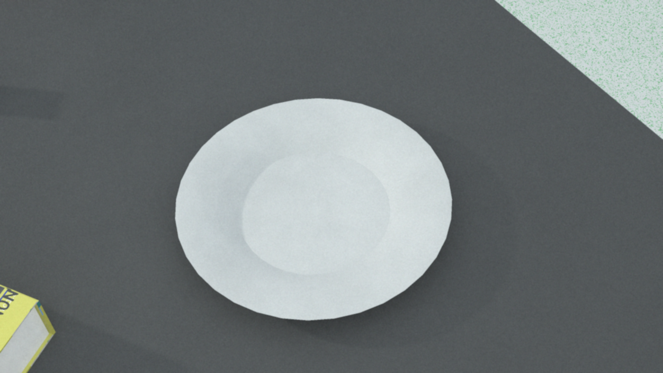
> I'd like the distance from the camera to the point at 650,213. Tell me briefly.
Roughly 20.5 inches from the viewpoint.
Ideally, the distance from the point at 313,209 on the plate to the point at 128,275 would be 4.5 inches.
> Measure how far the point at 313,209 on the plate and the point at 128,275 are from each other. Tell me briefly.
Approximately 4.2 inches.
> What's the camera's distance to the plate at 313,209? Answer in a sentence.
The camera is 20.7 inches from the plate at 313,209.
